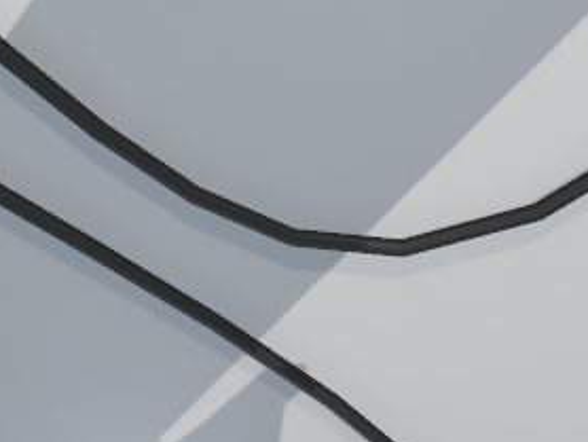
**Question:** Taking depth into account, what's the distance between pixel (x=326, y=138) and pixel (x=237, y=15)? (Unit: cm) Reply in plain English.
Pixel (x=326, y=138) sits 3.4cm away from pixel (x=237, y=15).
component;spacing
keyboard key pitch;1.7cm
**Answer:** Pixel (x=326, y=138) and pixel (x=237, y=15) are 3.4cm apart.

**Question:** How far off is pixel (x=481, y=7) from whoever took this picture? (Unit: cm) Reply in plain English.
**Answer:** The distance between the lens and pixel (x=481, y=7) is 18.4cm.

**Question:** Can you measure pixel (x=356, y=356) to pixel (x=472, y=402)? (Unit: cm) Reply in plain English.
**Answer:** The vector from pixel (x=356, y=356) to pixel (x=472, y=402) has a length of 3.8cm.

